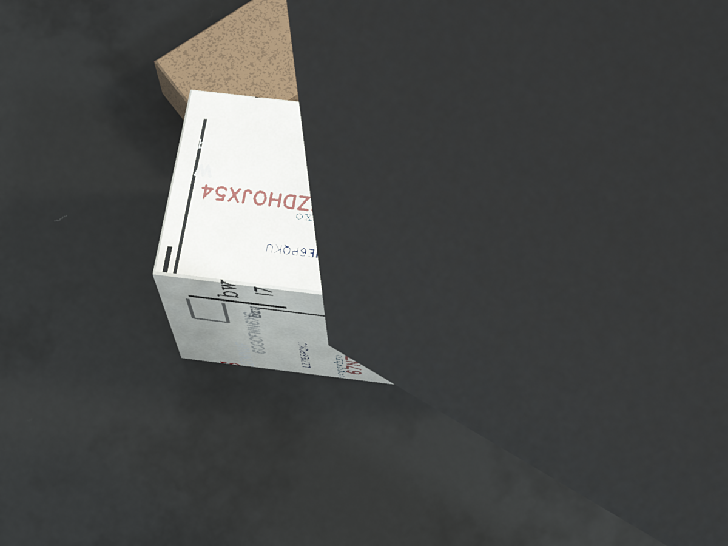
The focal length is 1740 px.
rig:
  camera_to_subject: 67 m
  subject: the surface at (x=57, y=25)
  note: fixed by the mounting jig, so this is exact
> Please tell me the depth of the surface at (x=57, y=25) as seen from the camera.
About 67 centimeters, going by the photo. Is 67 m a typo?
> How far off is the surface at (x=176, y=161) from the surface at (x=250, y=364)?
Somewhere around 9 centimeters.
